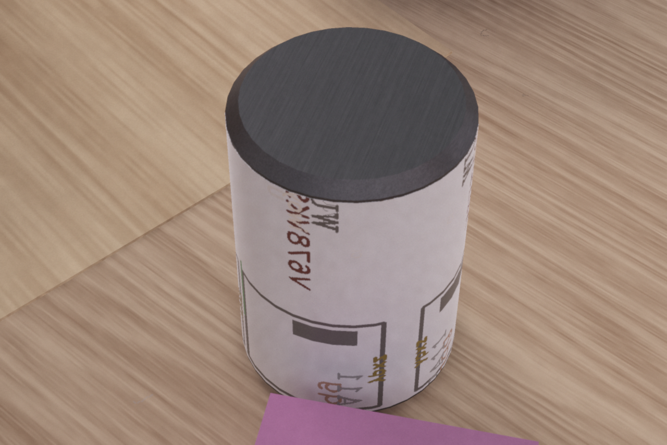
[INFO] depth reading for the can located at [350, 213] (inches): 14
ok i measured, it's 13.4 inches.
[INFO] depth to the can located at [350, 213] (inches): 13.4
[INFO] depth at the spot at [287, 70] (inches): 14.4
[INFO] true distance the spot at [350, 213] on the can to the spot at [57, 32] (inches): 9.7
